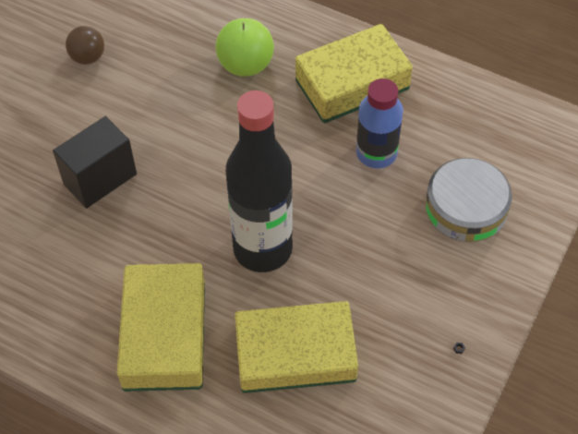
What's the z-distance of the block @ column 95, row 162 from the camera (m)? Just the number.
1.08
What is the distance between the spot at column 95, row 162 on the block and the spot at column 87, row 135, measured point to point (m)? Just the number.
0.034
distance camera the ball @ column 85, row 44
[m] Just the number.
1.195
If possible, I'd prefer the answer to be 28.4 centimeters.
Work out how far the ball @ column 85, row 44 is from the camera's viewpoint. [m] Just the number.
1.195
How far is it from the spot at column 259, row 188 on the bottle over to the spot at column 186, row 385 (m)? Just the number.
0.198
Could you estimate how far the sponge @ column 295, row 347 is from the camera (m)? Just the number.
1.005
